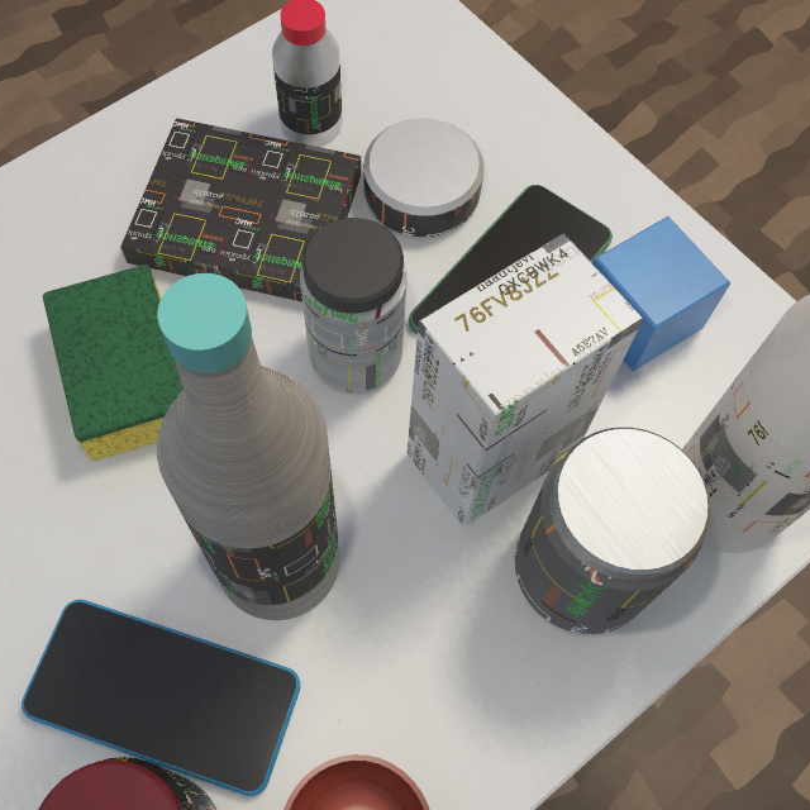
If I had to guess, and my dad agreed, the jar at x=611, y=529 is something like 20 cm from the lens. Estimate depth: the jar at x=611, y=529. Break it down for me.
Actual span ≈ 8.0 cm
Endpoints: (549, 471), (666, 587)
Apparent span = √((666 − 549)² + (587 − 471)²) = 165 px
Focal length ≈ 980 px
Depth = focal length × actual span / apparent span = 980 × 8.0 / 165 = 47.5 cm
